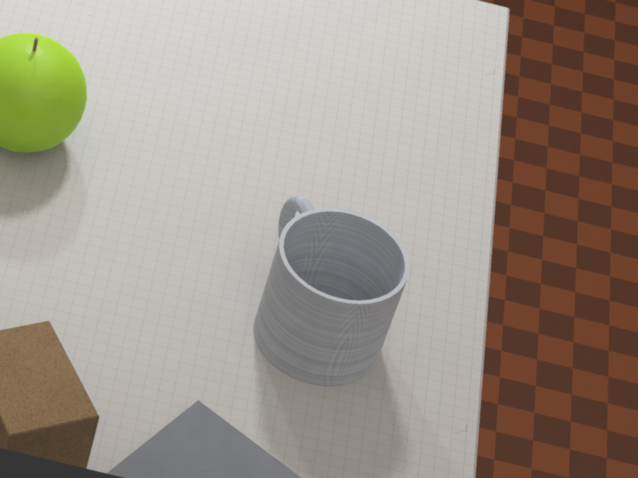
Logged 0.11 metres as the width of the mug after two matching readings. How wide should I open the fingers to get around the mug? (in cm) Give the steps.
True size = 11.0 cm (from the question)
No estimate is needed, so the answer is 11.0 cm.
